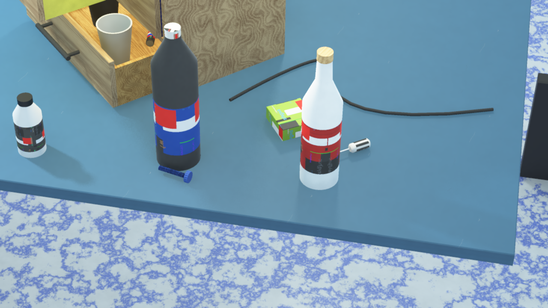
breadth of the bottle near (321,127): 0.07 metres
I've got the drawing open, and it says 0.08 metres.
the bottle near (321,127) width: 0.08 metres
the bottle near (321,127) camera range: 2.43 metres
